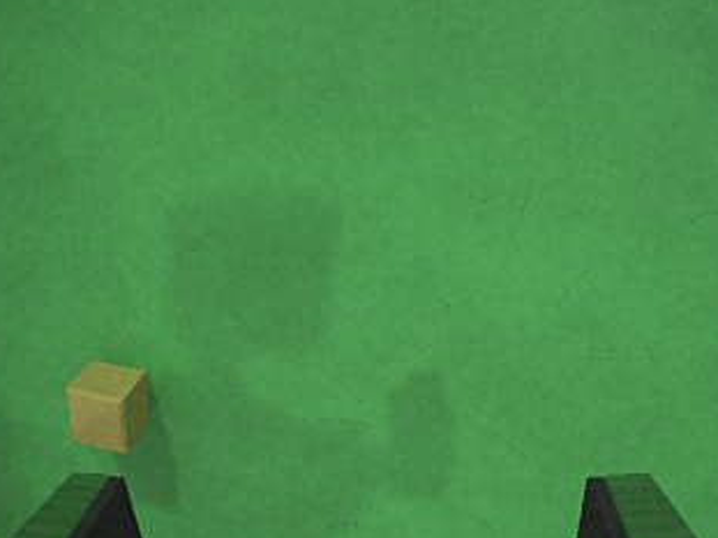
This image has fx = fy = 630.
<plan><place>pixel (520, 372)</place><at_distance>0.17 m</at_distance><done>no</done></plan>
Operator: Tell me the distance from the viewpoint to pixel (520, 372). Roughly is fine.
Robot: 0.18 m
